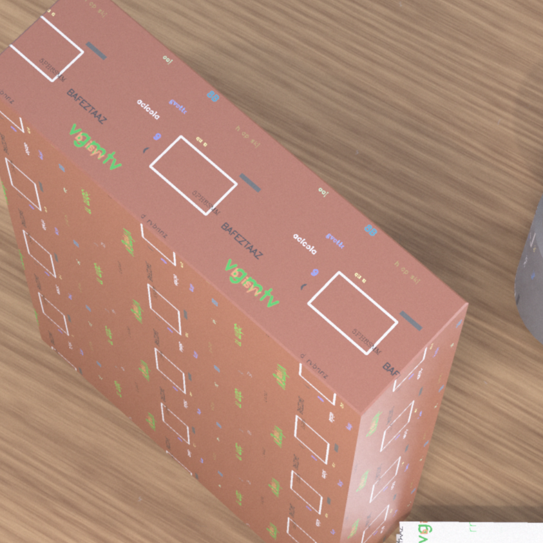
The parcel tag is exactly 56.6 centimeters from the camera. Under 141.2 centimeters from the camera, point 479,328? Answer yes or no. yes
